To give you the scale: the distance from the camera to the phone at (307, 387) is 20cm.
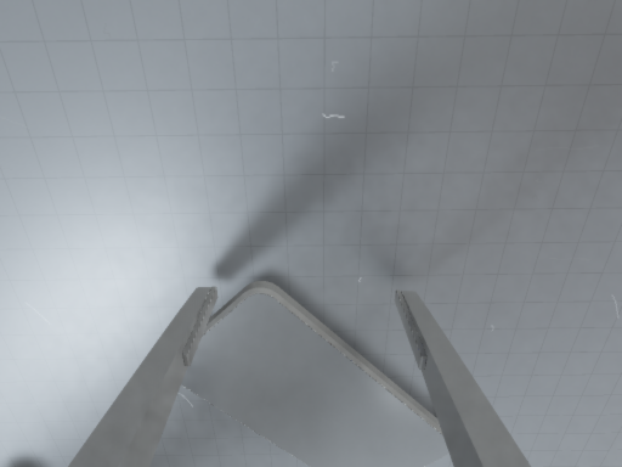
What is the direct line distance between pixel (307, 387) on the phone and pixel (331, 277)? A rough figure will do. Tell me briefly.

Straight line: 7cm.

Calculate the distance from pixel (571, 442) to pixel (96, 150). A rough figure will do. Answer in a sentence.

It comes to 33cm.

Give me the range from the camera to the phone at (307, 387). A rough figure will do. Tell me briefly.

Depth: 20cm.

